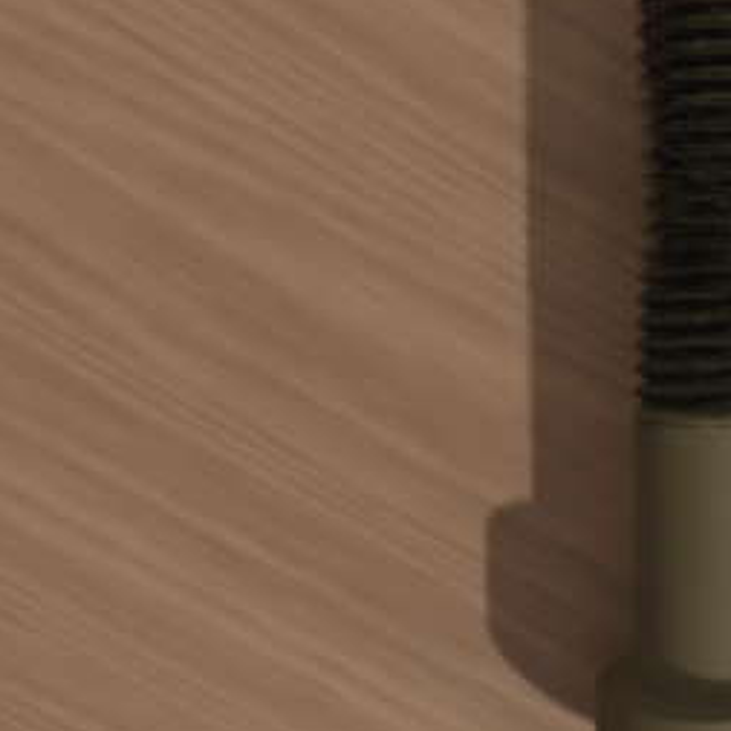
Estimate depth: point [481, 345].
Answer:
The camera is 0.21 meters from point [481, 345].
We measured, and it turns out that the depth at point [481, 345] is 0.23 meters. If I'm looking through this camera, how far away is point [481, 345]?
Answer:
0.23 meters, going by the figure you gave.
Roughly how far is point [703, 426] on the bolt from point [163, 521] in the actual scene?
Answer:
0.09 meters
